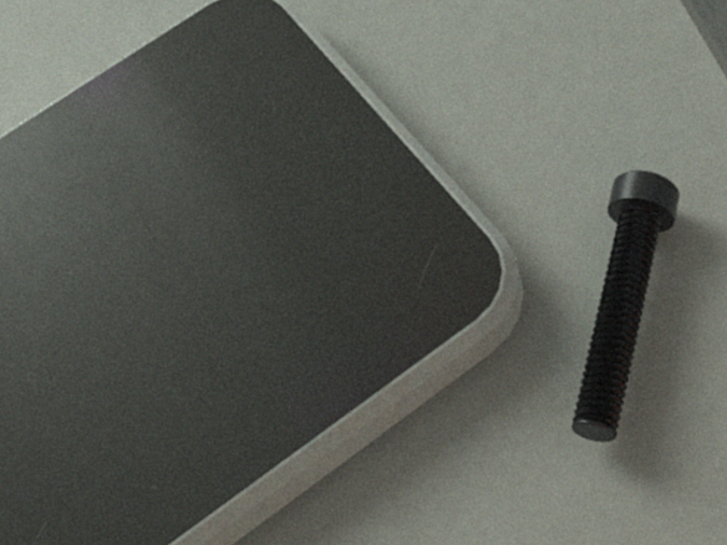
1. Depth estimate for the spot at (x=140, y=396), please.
About 19.7 cm
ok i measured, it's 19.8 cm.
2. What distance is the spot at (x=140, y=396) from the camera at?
19.8 cm
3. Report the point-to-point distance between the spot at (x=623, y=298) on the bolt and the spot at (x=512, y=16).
About 5.7 cm
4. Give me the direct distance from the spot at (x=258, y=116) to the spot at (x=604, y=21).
About 5.5 cm
